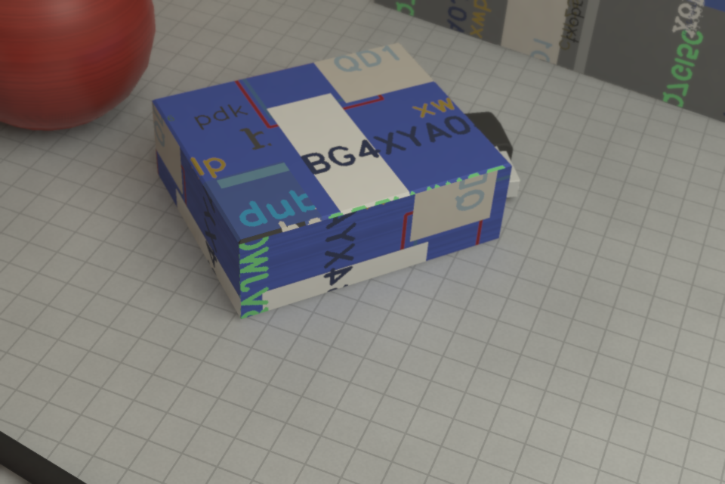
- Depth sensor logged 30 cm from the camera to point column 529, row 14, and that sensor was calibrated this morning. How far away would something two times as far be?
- 60 cm
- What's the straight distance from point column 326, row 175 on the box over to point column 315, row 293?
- 2.4 cm
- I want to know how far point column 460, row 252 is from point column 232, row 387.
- 6.1 cm
